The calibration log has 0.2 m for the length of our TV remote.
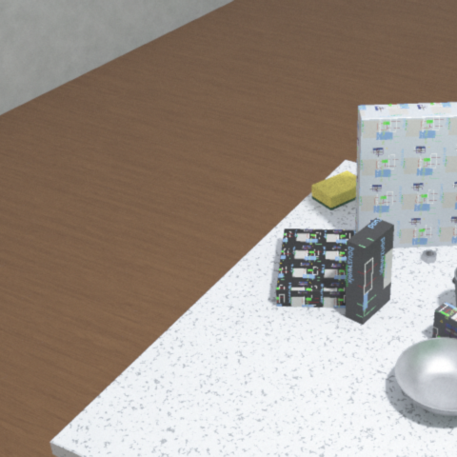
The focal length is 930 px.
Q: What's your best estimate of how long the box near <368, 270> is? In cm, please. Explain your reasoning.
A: Depth ≈ 159.4 cm
Edges: (365, 321), (371, 222)
Size in pixels = √((371 − 365)² + (321 − 222)²) = 99 px
True size = depth × size in pixels ÷ focal length = 159.4 × 99 ÷ 930 = 17.0 cm
